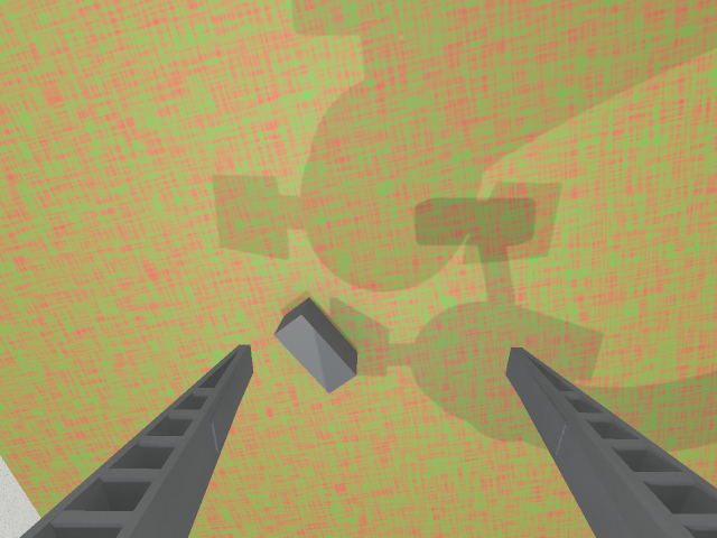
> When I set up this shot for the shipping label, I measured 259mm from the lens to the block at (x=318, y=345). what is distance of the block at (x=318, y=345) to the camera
259mm.
